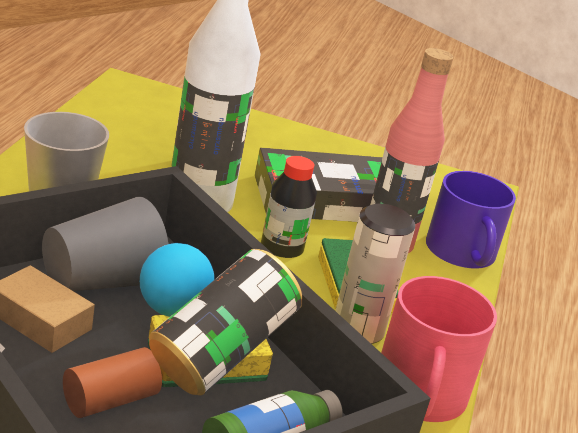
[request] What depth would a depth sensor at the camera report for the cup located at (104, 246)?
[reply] 97.9 cm
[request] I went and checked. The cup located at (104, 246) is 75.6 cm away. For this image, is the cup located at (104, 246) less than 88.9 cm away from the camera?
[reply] yes
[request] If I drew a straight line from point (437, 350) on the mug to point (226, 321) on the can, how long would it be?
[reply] 14.3 cm
